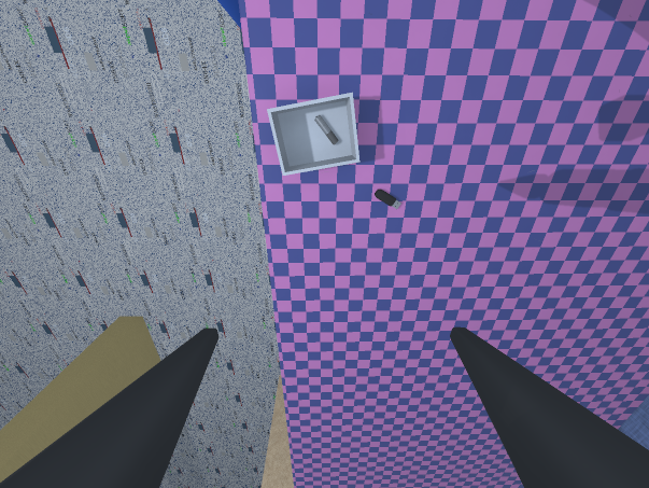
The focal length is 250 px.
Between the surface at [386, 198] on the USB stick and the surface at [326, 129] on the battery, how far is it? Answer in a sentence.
The direct distance between the surface at [326, 129] on the battery and the surface at [386, 198] on the USB stick works out to 14.2 cm.
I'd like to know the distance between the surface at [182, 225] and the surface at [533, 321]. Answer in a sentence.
The segment joining the surface at [182, 225] and the surface at [533, 321] has a length of 154.3 cm.
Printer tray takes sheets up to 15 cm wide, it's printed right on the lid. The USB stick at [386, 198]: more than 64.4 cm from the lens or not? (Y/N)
N.
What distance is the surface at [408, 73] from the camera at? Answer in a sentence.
Measured from the camera, the surface at [408, 73] is 34.5 cm away.
